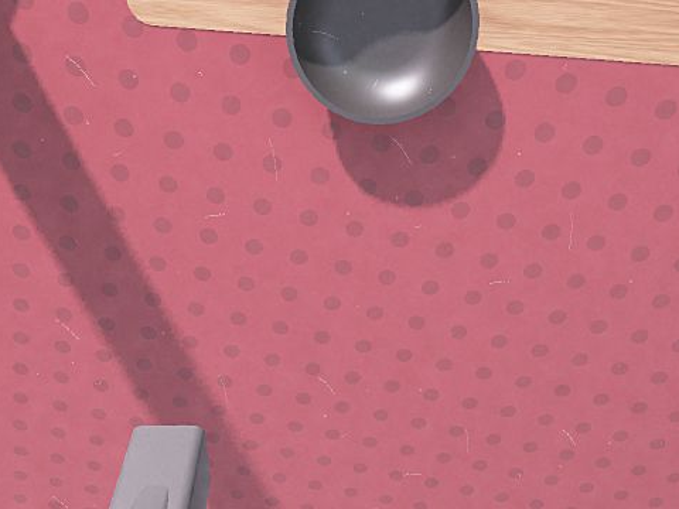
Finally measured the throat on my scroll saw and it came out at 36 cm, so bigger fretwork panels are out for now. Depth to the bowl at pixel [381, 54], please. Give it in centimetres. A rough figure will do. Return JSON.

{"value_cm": 32}

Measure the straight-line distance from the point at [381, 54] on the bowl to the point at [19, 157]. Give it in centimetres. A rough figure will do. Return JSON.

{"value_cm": 20}

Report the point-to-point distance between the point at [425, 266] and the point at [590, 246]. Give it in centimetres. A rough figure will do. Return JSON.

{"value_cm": 9}

